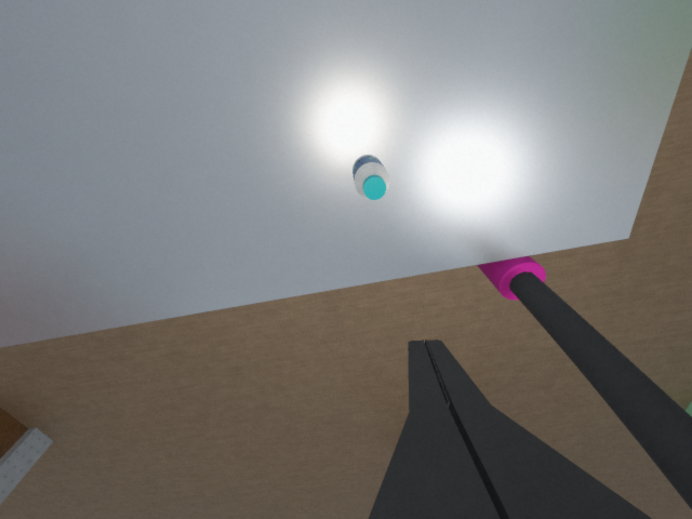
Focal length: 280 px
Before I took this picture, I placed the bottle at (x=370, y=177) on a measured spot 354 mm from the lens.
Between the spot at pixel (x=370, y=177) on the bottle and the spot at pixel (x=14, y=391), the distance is 2549 mm.
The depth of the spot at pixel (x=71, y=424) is 1839 mm.
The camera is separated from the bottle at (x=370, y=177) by 354 mm.
